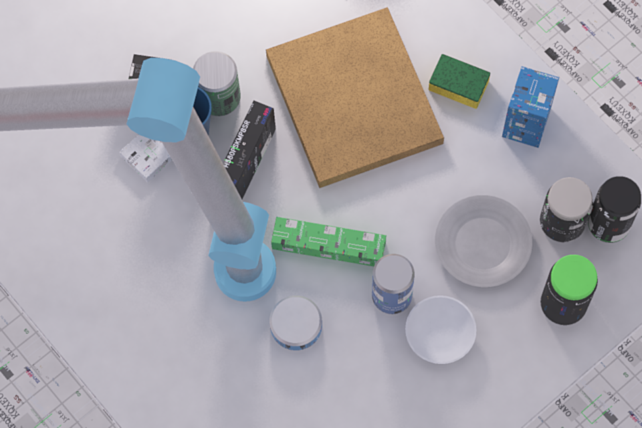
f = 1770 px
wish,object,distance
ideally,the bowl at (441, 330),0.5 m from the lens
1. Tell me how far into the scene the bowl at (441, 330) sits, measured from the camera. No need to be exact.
2.9 m
